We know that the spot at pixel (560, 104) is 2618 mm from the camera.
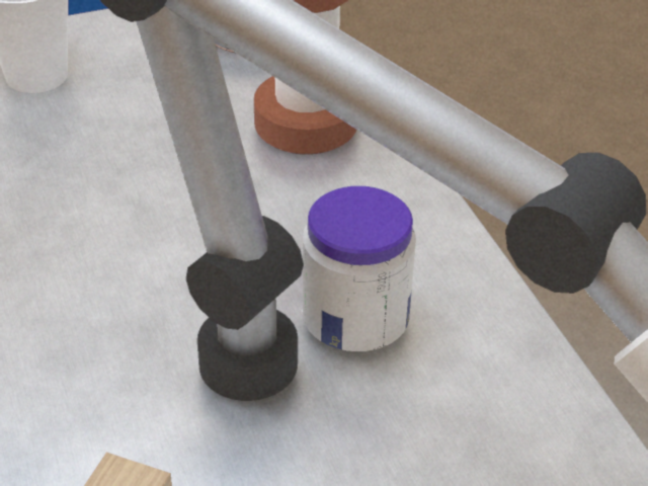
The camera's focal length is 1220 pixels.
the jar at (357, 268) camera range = 873 mm
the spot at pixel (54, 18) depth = 1139 mm
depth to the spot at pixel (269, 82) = 1144 mm
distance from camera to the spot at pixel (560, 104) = 2618 mm
